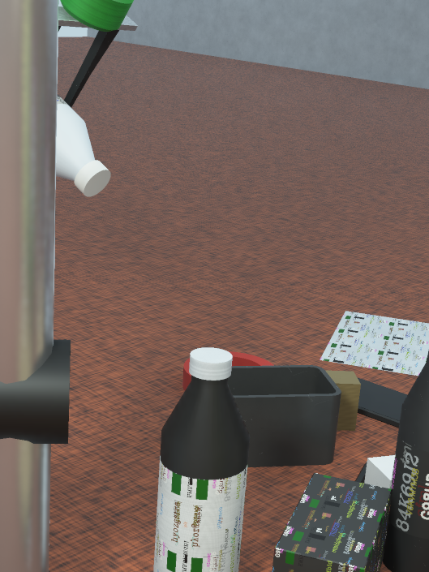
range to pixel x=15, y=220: 593 mm.
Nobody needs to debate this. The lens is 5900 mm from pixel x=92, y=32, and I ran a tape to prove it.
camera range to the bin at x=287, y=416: 1008 mm.
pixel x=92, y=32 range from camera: 5900 mm.
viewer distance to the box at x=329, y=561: 738 mm.
